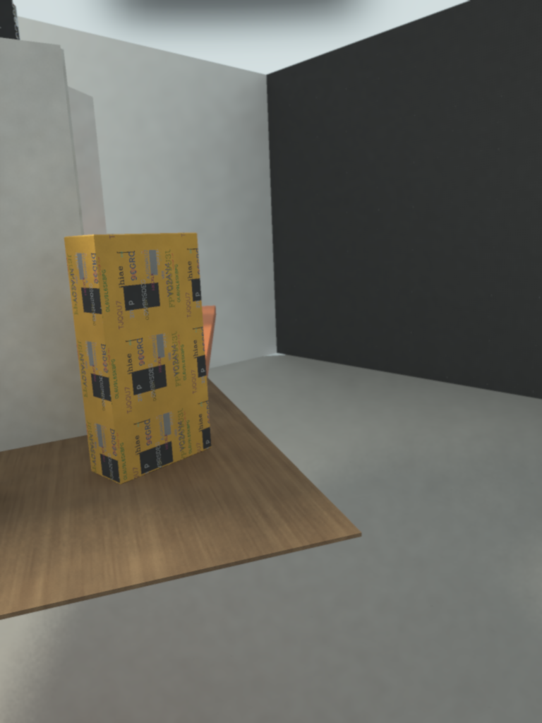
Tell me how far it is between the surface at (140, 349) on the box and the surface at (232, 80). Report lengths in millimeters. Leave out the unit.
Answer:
4773
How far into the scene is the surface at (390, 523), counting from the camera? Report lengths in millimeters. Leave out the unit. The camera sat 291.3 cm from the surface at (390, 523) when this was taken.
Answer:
2913
